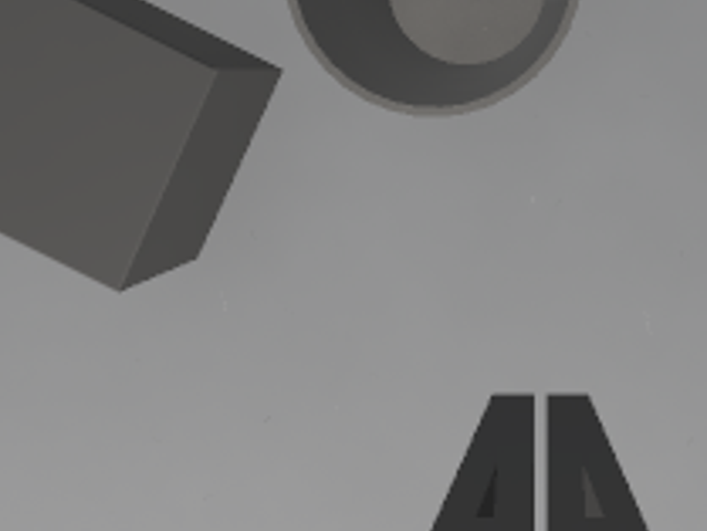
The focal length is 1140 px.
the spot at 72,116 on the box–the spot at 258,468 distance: 6.4 inches
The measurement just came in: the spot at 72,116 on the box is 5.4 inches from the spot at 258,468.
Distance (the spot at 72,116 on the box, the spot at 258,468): 5.4 inches
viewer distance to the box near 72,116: 12.9 inches
